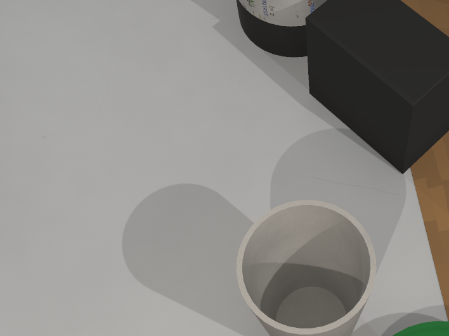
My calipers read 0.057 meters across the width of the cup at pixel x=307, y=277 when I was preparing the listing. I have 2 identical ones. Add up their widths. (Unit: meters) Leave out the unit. 0.114
